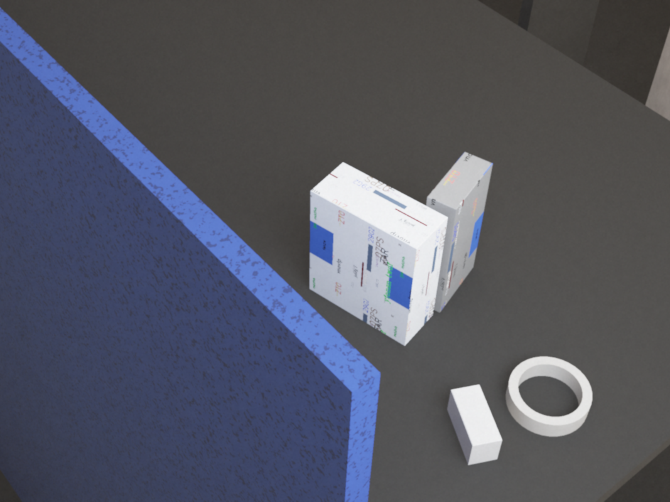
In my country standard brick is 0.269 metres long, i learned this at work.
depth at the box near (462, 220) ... 1.226 metres
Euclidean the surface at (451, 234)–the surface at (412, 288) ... 0.08 metres
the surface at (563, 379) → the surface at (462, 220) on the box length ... 0.232 metres
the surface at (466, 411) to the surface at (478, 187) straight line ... 0.266 metres
